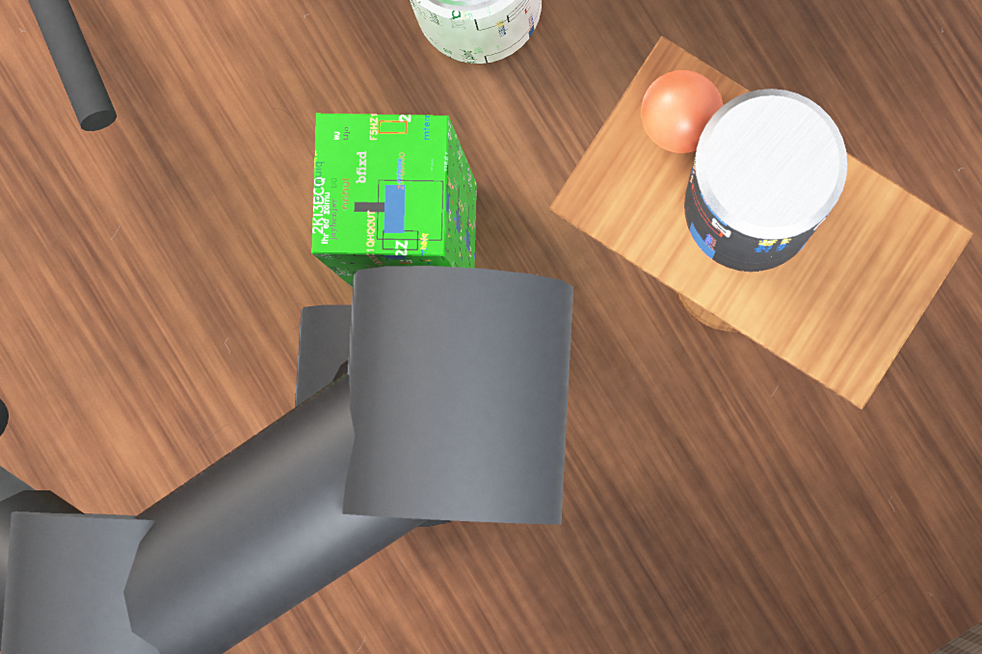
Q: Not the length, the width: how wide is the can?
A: 0.065 metres.
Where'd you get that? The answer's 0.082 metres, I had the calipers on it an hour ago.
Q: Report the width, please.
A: 0.082 metres.
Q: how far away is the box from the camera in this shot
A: 1.153 metres.
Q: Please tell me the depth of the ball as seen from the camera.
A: 1.093 metres.
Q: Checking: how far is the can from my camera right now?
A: 0.984 metres.
